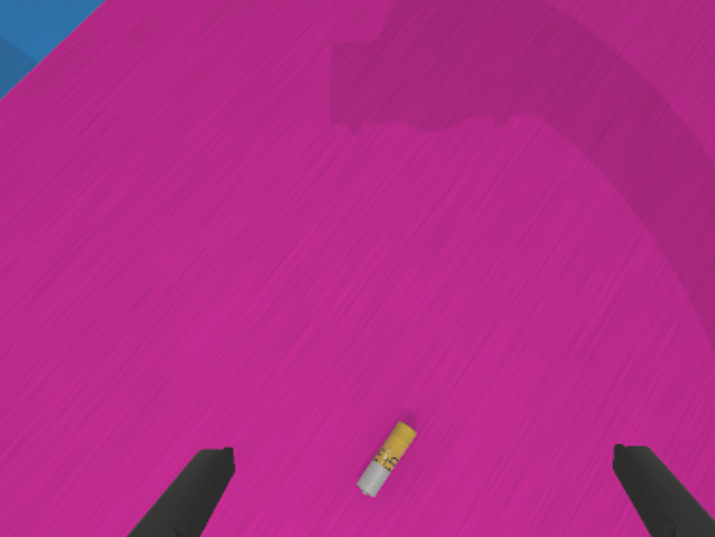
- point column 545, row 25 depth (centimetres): 50.5
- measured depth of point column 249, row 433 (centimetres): 40.2
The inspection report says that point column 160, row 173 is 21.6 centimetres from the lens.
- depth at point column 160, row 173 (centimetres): 21.6
